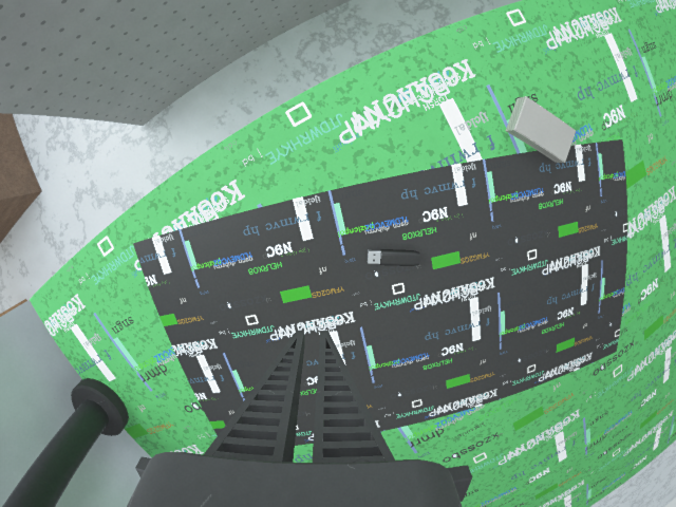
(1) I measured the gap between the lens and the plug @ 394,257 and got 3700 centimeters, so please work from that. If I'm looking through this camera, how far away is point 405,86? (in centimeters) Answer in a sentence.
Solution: I'd estimate 28.9 centimeters.
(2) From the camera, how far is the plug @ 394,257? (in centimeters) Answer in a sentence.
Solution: Roughly 32.1 centimeters. The 3700 centimeters figure must have the wrong number or unit.
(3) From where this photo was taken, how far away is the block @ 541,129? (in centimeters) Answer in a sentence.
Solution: It's about 28 centimeters away.
